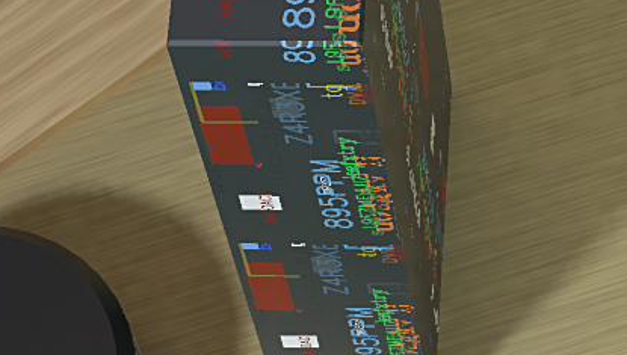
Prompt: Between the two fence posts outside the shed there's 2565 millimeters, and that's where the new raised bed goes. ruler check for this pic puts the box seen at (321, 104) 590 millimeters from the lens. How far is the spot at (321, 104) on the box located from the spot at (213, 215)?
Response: 176 millimeters

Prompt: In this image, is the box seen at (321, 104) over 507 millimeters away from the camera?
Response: yes

